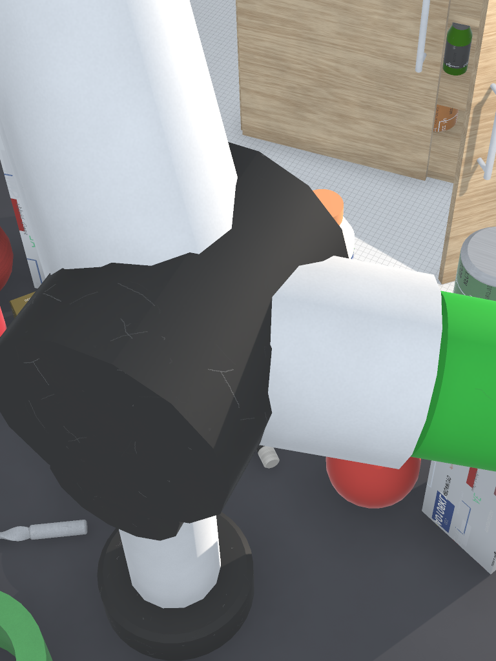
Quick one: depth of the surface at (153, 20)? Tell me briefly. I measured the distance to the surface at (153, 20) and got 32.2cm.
The answer is 32.2cm.

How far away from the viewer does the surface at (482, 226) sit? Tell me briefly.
Depth: 209cm.

